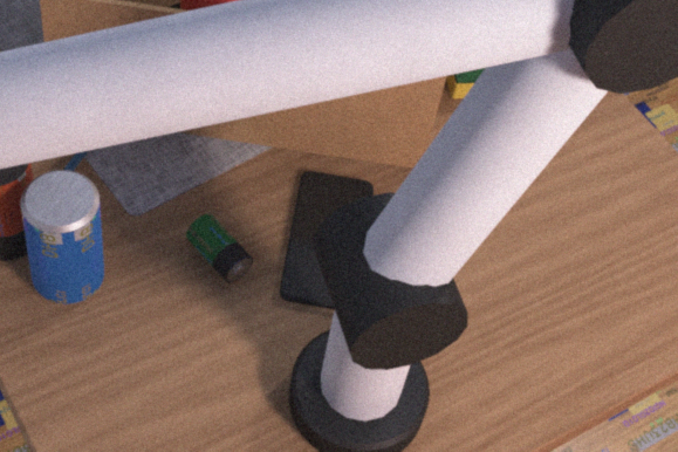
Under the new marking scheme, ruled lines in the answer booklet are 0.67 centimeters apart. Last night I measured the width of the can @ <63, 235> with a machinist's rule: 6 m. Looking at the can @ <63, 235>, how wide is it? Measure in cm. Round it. That 6 m doesn't fit this picture. I'd estimate 6 centimeters.
